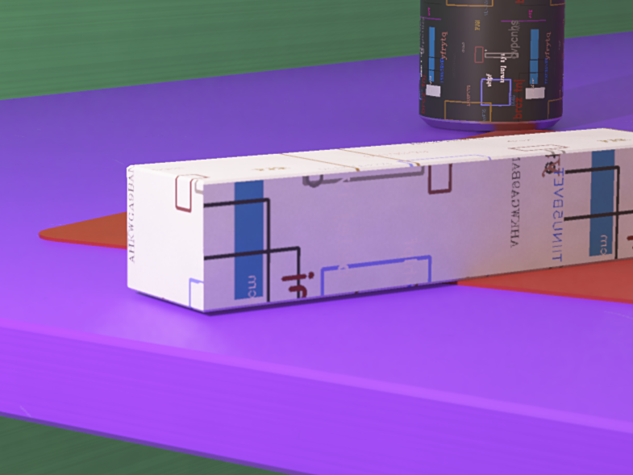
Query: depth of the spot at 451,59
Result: 107 cm
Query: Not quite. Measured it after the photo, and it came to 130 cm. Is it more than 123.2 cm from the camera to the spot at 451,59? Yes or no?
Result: yes
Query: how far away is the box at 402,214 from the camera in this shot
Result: 78.2 cm
